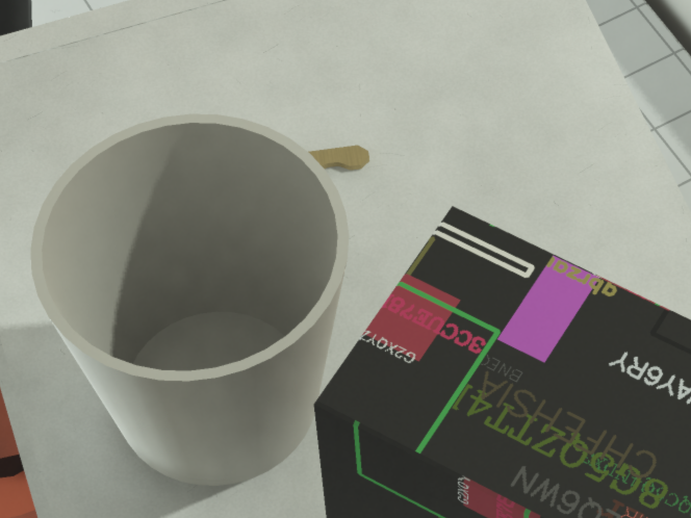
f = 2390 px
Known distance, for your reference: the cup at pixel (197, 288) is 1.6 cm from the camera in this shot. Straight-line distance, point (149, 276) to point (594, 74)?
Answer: 16.4 cm
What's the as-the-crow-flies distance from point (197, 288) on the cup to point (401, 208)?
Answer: 7.2 cm
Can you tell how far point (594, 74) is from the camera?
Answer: 76 cm
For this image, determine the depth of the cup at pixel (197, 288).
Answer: About 70.5 cm, going by the photo. Is 1.6 cm a typo?
